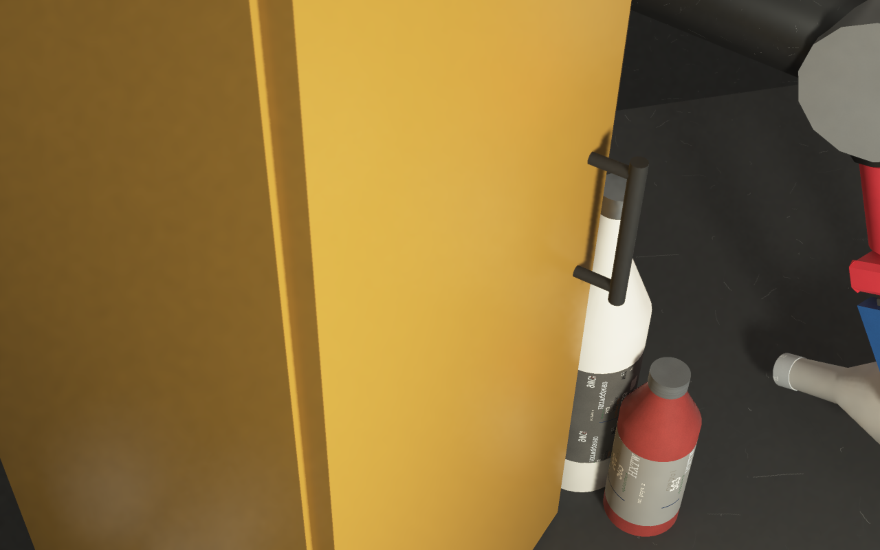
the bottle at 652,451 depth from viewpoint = 36.2 in
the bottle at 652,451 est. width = 2.4 in
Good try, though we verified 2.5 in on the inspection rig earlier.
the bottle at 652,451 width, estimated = 2.5 in
